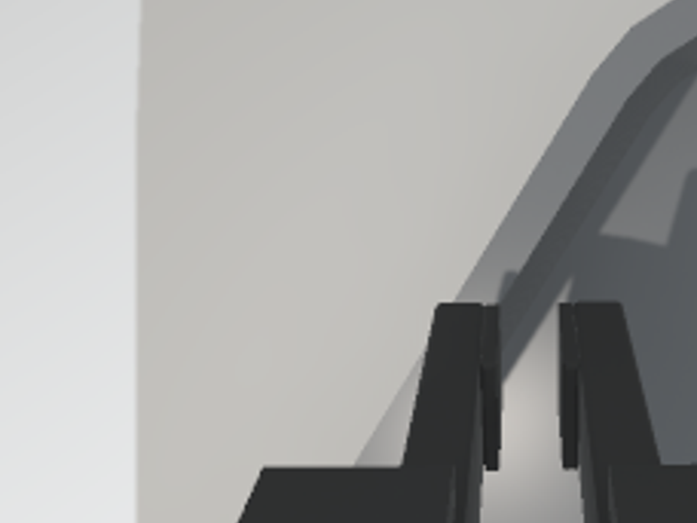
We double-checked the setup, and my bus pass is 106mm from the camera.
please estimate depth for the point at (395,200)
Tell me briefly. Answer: Estimated at 140mm.
